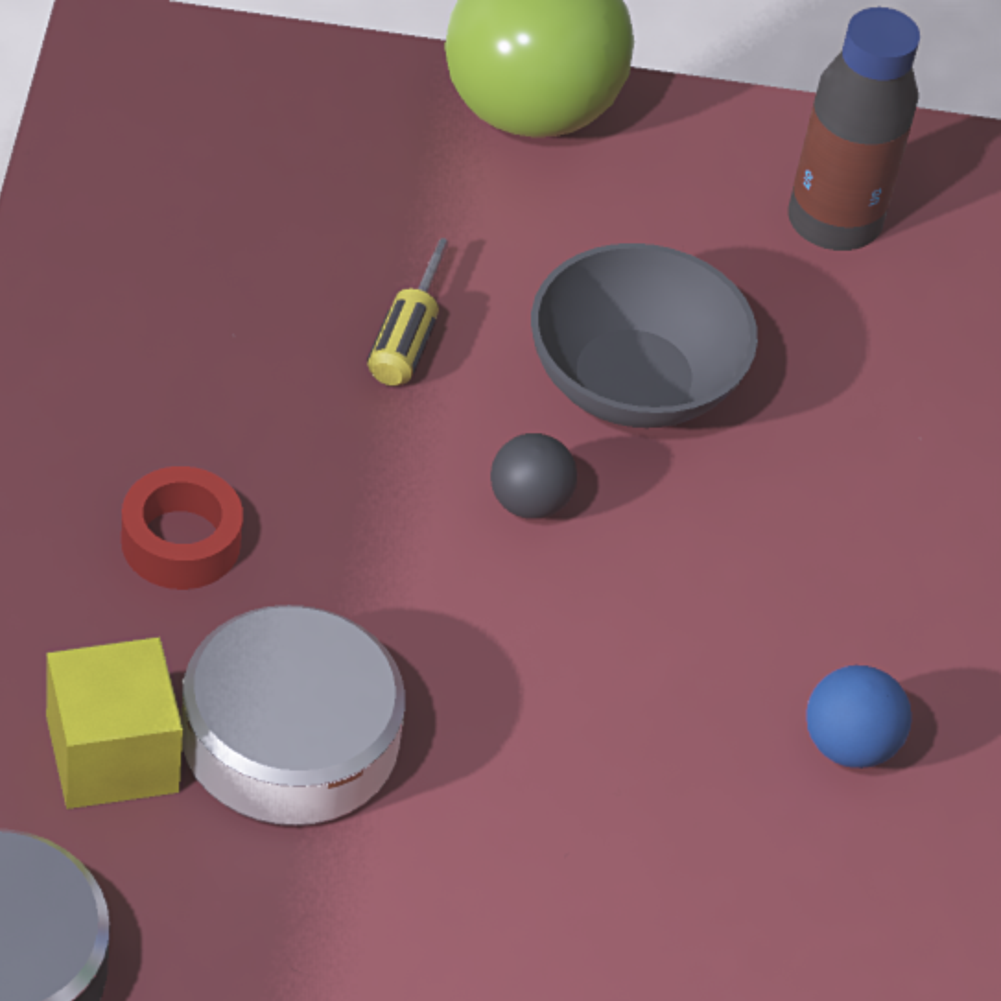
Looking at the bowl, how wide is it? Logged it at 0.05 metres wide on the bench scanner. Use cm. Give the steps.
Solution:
Real size: about 5.0 cm (your figure)
There's nothing to calculate: the width is 5.0 cm.
